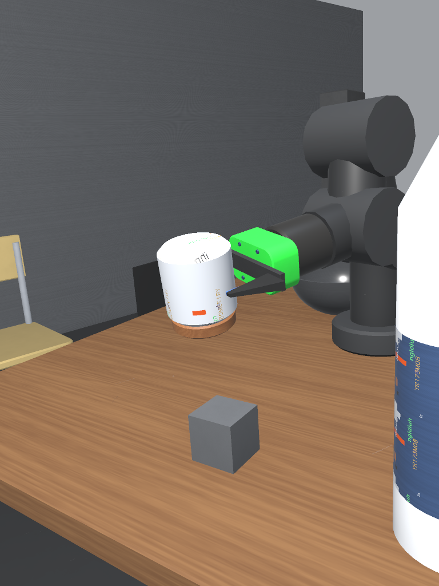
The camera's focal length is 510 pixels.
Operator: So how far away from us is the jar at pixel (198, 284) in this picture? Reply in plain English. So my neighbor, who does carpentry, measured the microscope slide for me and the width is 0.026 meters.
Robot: The jar at pixel (198, 284) sits about 0.507 meters away.
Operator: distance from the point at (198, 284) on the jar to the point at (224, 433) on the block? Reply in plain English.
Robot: 0.147 meters
